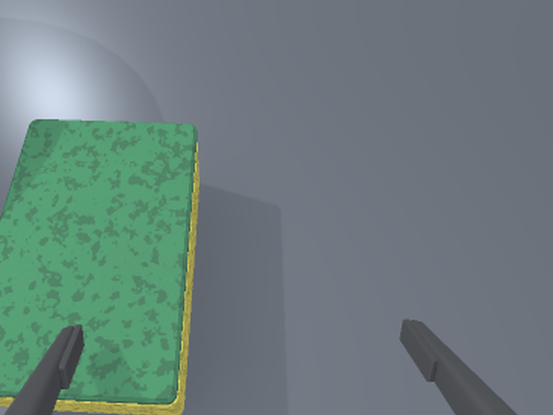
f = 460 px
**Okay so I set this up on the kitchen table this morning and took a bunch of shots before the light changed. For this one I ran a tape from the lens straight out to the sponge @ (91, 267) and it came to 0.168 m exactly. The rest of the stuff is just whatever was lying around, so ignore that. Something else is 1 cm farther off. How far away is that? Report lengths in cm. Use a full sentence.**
That would be 17.8 cm.

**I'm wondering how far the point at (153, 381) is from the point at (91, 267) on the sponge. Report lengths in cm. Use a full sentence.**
Between the point at (91, 267) on the sponge and the point at (153, 381), the distance is 4.9 cm.

